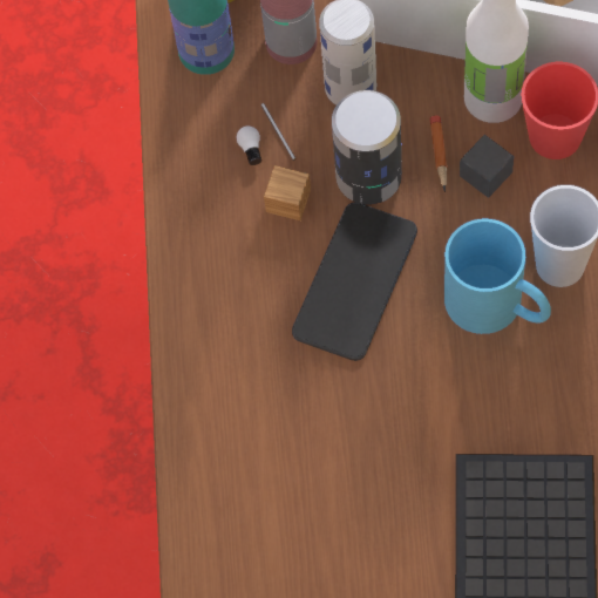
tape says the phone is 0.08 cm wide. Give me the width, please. It looks closer to 0.08 m, so I'd double-check that 0.08 cm.
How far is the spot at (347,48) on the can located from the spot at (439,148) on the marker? 0.15 m
